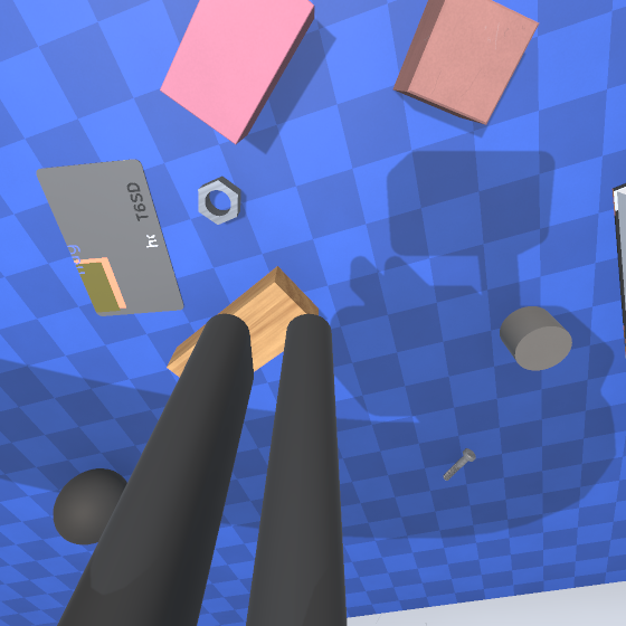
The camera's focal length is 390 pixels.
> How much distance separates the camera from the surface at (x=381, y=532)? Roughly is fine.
36 centimetres
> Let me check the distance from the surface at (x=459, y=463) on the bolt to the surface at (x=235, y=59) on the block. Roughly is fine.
29 centimetres
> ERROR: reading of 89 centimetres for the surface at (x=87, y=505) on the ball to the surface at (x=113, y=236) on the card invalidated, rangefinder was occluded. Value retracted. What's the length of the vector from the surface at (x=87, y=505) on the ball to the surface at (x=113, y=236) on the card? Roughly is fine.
19 centimetres
